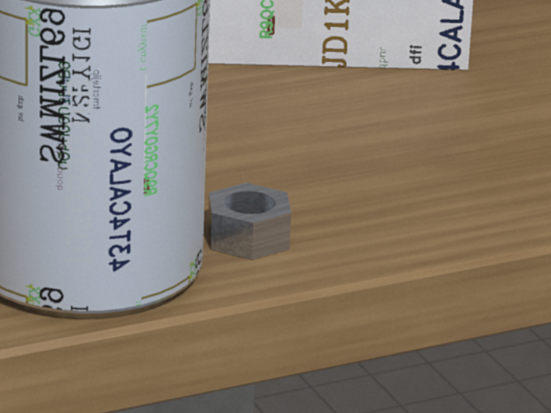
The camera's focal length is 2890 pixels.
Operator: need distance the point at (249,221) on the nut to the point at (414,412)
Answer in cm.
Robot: 156.8 cm.
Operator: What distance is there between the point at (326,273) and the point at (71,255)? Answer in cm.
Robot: 9.2 cm.
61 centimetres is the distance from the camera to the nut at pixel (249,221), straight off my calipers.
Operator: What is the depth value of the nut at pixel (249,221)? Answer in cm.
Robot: 61 cm.
